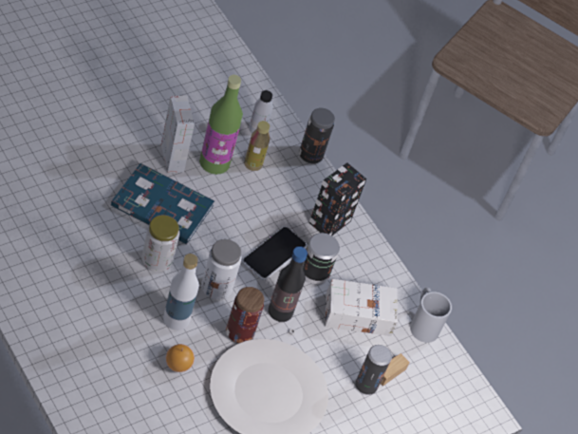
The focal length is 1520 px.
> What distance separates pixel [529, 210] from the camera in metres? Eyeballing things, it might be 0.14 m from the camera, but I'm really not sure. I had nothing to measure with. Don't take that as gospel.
5.05 m
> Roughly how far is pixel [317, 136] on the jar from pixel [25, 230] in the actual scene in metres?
0.74 m
